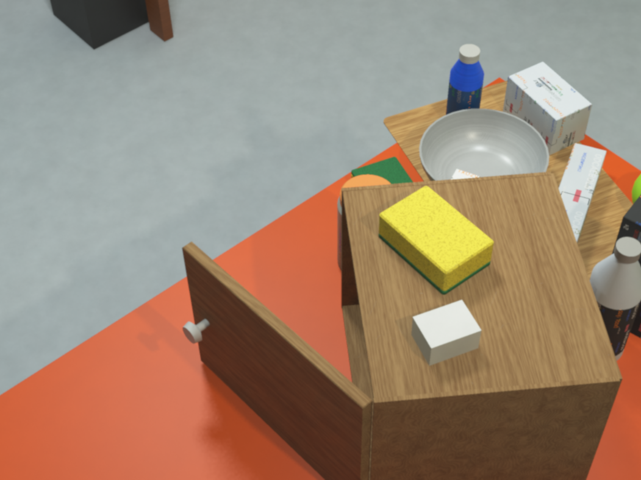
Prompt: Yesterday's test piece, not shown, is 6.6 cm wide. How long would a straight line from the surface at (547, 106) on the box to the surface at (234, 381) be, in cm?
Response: 63.7 centimetres

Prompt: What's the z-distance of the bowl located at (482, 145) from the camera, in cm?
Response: 162.7 centimetres

